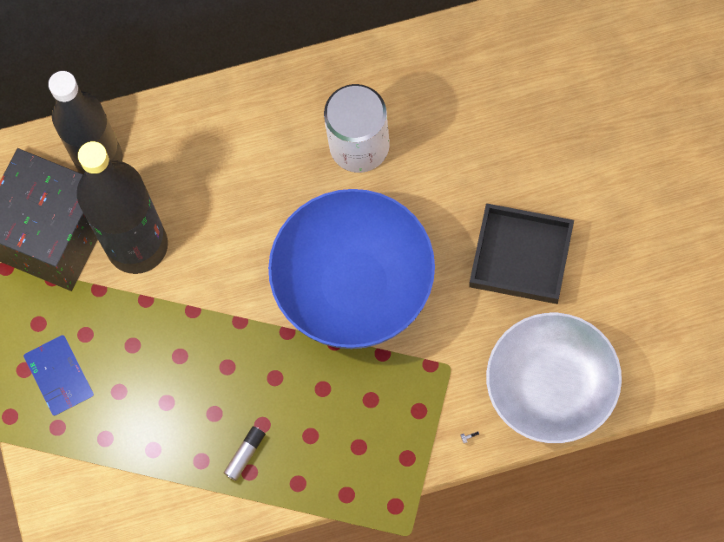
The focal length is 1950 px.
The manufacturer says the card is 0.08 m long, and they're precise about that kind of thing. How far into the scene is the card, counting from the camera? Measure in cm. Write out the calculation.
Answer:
True size ≈ 8.0 cm (given)
Edge pixels: (43, 344), (73, 405)
Apparent size = √((73 − 43)² + (405 − 344)²) = 68 px
Depth = focal length × true size ÷ apparent size = 1950 × 8.0 ÷ 68 = 229.4 cm
